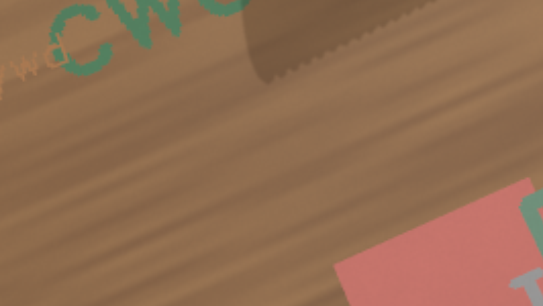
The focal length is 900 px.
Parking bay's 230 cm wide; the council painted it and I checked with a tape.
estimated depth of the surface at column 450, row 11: 16.8 cm
